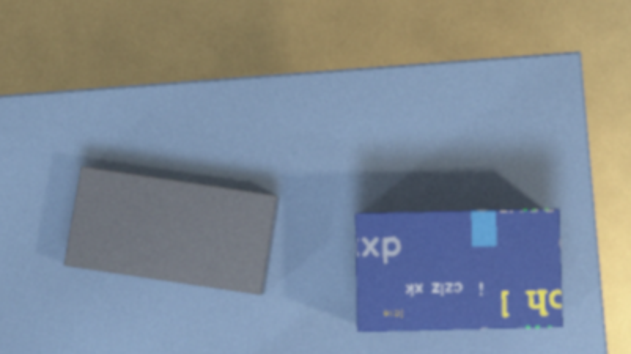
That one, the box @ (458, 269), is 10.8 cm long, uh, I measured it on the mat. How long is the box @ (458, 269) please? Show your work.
Real span ≈ 10.8 cm (your figure)
No estimate is needed, so the answer is 10.8 cm.
